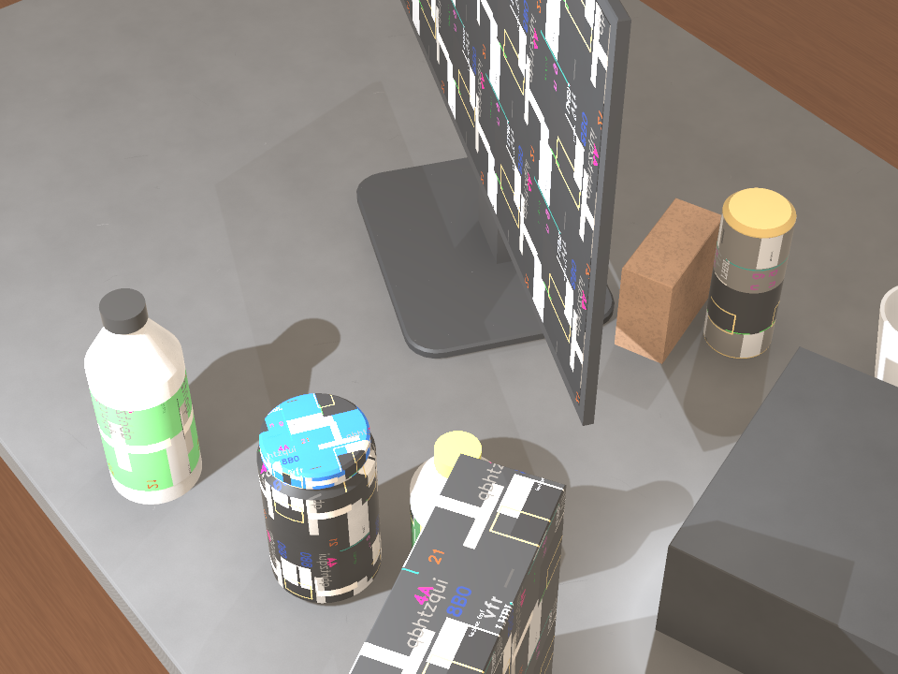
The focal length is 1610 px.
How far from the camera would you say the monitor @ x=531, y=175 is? roughly 43.1 inches
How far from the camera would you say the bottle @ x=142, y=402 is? roughly 42.1 inches
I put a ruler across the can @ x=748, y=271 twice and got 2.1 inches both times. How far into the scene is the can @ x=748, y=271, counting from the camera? roughly 47 inches
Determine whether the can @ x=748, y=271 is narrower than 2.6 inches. yes
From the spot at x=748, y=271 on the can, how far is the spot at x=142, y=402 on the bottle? roughly 17.8 inches
